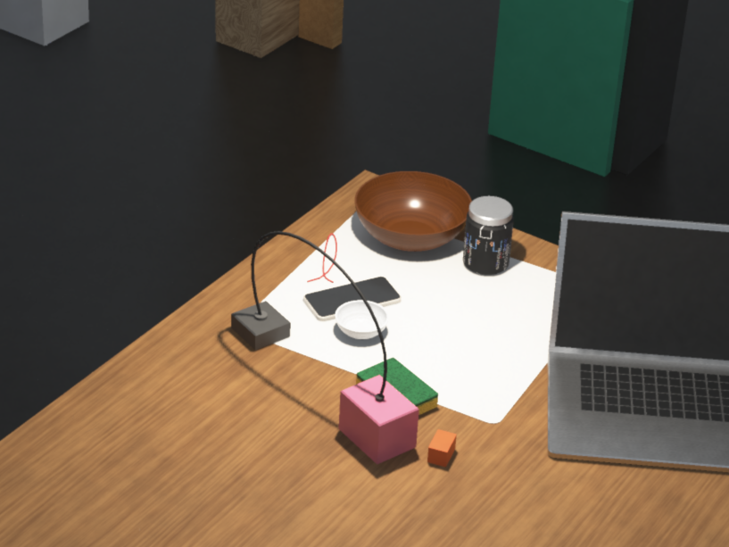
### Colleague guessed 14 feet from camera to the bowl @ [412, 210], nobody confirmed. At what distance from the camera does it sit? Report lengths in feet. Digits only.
10.6

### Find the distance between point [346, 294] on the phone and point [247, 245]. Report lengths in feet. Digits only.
5.5

